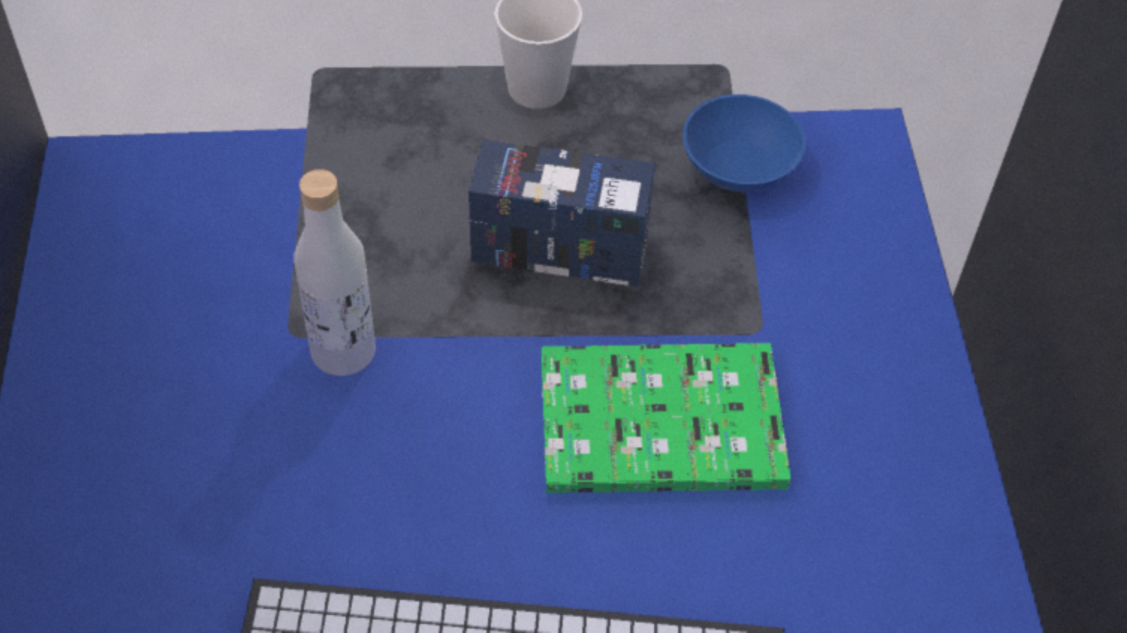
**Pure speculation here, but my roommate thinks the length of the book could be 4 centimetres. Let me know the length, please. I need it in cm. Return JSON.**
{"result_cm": 21}

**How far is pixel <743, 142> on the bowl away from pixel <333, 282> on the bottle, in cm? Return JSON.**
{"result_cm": 50}

